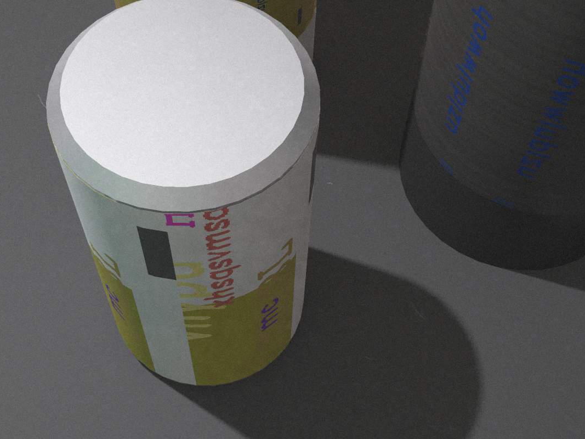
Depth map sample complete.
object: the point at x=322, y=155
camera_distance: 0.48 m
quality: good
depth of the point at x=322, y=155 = 0.48 m.
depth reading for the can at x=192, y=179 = 0.28 m.
